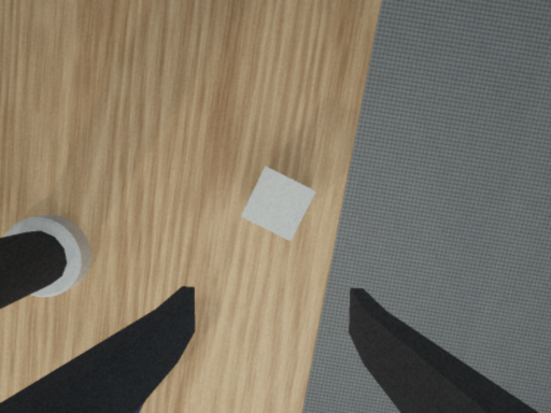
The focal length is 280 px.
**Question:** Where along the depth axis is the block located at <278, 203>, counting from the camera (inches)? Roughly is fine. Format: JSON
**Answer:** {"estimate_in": 10}

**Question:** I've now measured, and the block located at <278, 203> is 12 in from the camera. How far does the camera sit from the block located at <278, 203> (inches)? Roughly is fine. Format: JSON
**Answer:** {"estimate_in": 12}

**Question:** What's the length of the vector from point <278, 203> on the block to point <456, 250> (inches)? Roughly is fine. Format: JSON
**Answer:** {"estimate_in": 52}

